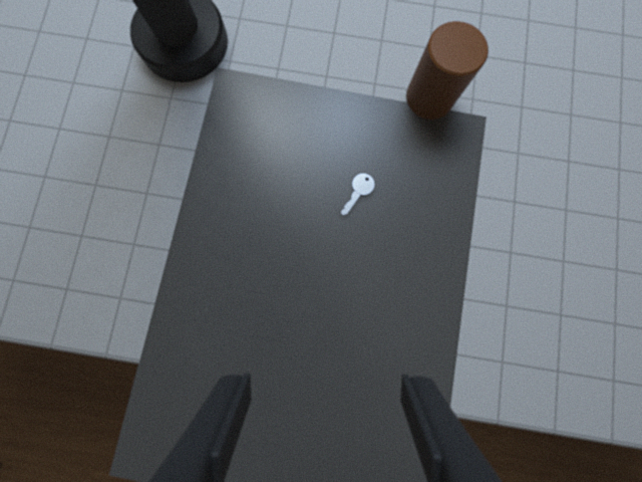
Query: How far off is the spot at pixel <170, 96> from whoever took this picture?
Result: ~32.7 centimeters
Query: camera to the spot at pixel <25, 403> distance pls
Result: ~116.2 centimeters
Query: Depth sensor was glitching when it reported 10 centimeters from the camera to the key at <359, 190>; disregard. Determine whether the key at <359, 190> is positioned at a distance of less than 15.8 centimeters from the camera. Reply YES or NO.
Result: NO
